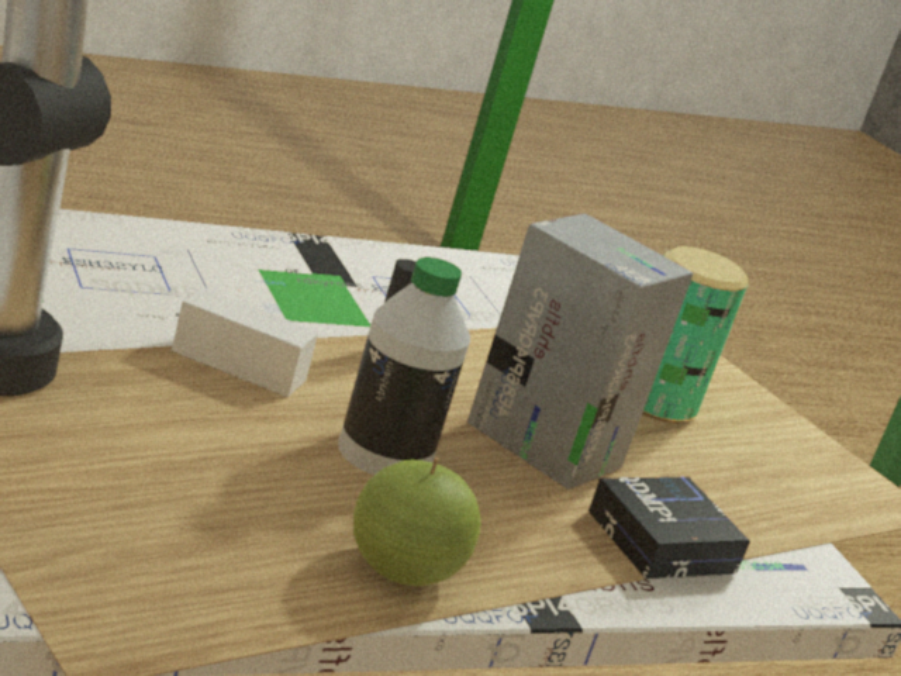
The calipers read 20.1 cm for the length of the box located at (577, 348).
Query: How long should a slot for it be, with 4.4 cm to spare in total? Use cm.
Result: Going by the figure you gave, it's 24.5 cm.
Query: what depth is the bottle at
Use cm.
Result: Depth: 116.3 cm.
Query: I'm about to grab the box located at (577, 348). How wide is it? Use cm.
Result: 13.3 cm wide.
